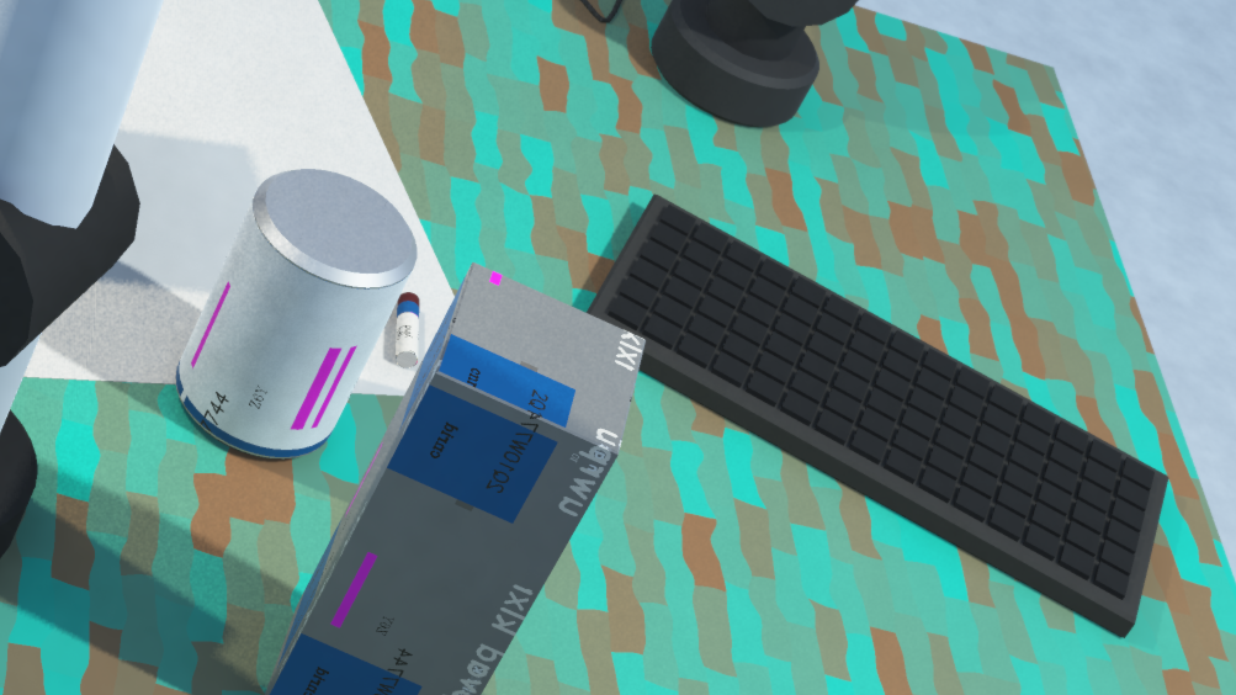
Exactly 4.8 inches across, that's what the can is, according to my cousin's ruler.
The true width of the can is 4.8 inches.
